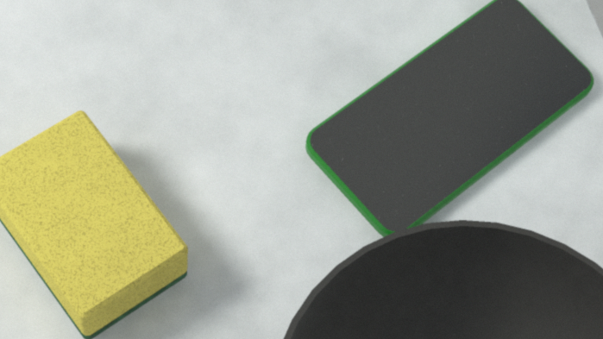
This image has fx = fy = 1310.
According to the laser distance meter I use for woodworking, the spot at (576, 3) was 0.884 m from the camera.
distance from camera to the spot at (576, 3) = 0.884 m.
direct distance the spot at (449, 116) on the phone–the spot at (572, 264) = 0.153 m.
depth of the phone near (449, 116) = 0.826 m.
